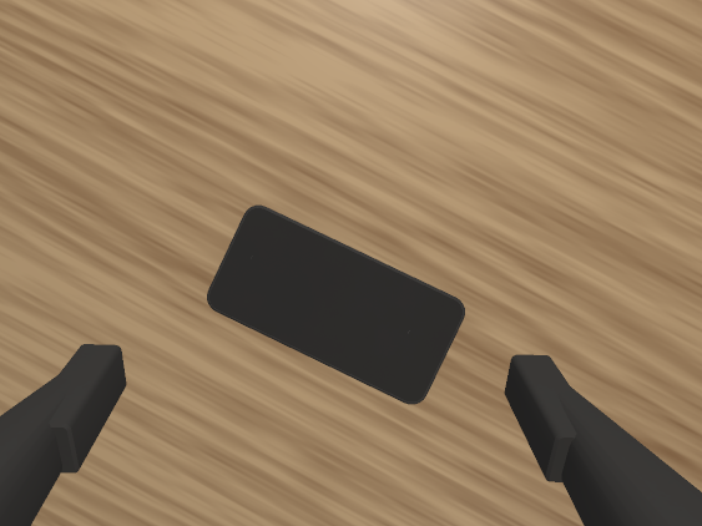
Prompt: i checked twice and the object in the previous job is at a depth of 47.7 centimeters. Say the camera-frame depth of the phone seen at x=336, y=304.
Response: The phone seen at x=336, y=304 is at a depth of 35.3 centimeters.

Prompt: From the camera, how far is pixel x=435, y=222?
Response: Pixel x=435, y=222 is at a depth of 36 centimeters.

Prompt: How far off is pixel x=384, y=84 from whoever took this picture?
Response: Relative to the camera, pixel x=384, y=84 sits at a depth of 36 centimeters.

